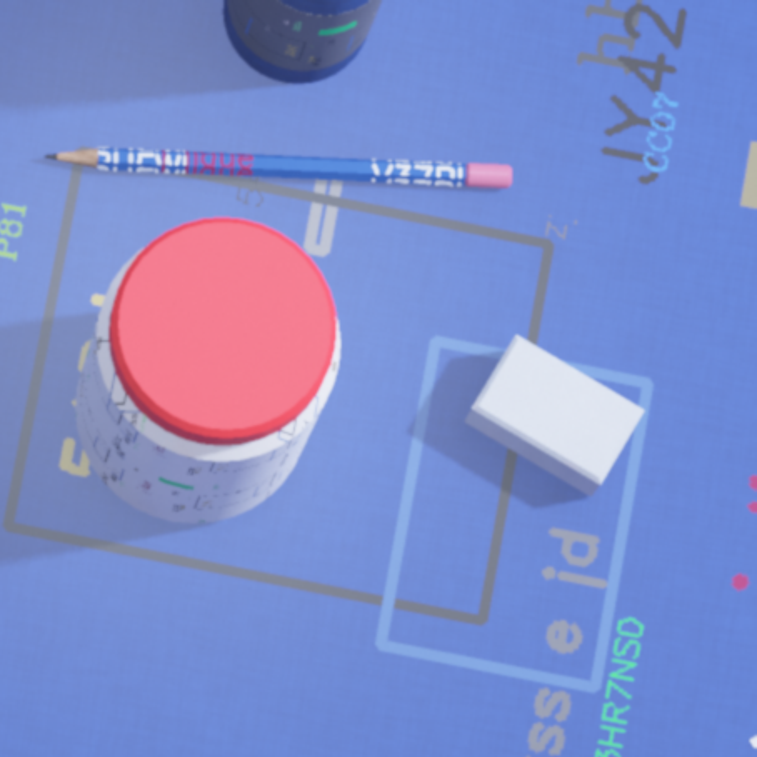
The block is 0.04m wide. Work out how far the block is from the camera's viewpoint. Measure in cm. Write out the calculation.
Actual span ≈ 4.0 cm (given)
Opposite edges: (528, 459), (580, 372)
Span in pixels = sqrt((580 - 528)^2 + (459 - 372)^2) = 101 px
Focal length ≈ 6360 px
Distance from the camera = focal length * actual span / span in pixels = 6360 * 4.0 / 101 = 251.9 cm
